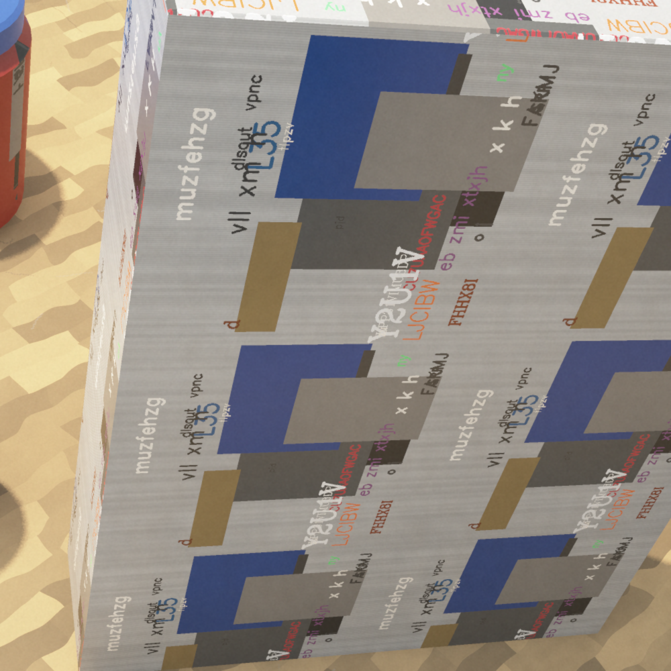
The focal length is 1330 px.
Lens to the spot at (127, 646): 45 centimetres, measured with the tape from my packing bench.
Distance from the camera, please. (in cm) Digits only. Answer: 45
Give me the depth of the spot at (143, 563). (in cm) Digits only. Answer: 41.6
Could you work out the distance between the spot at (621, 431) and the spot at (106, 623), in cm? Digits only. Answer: 17.8
